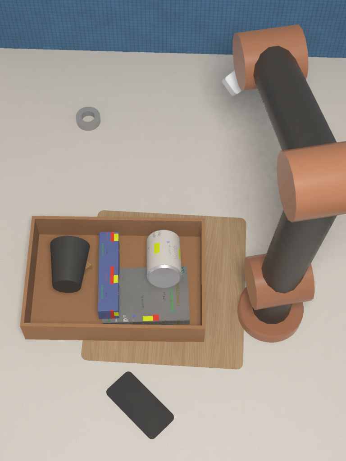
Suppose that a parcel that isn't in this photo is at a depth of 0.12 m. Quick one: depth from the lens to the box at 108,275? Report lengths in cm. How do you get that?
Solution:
Actual span ≈ 4.4 cm
Edge pixels: (98, 275), (119, 275)
Span in the image = 119 - 98 = 21 px
Focal length ≈ 840 px
Distance from the camera = focal length * actual span / span in the image = 840 * 4.4 / 21 = 176.0 cm
